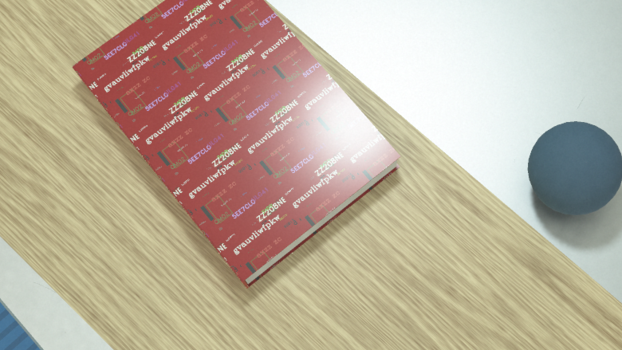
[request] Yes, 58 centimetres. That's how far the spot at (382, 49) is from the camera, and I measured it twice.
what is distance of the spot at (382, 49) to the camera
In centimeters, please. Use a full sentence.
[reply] The distance between the lens and the spot at (382, 49) is 58 centimetres.
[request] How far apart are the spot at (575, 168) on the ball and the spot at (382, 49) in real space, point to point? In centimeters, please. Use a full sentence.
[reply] A straight line from the spot at (575, 168) on the ball to the spot at (382, 49) would be 13.9 centimetres long.
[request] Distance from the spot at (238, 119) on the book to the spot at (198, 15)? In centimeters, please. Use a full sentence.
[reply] From the spot at (238, 119) on the book to the spot at (198, 15) it is 6.7 centimetres.
